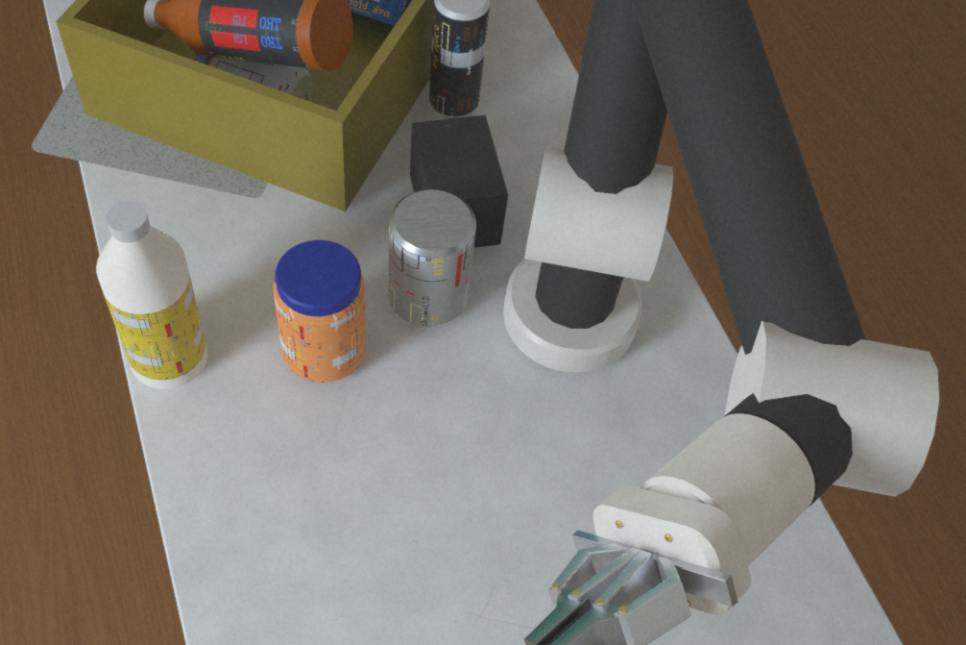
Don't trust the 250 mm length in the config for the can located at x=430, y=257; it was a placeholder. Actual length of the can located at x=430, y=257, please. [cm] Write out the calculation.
Distance ≈ 95.6 cm
Edge pixels: (430, 325), (433, 190)
Size in the image = √((433 − 430)² + (325 − 190)²) = 135 px
Focal length ≈ 1090 px
Physical size = distance × size in the image / focal length = 95.6 × 135 / 1090 = 11.8 cm
